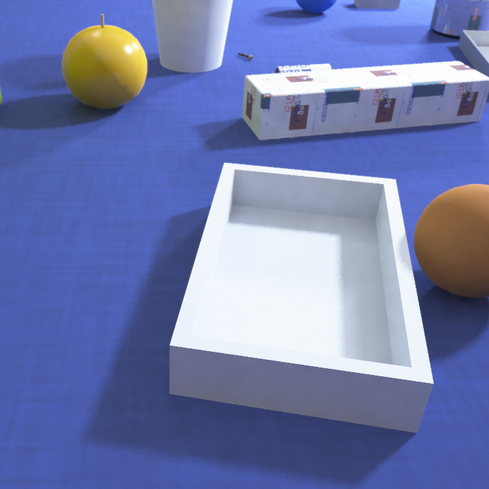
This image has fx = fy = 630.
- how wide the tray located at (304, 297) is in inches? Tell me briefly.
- 4in wide.
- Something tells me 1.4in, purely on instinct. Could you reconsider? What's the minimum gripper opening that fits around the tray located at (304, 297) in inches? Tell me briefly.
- Around 4in across.
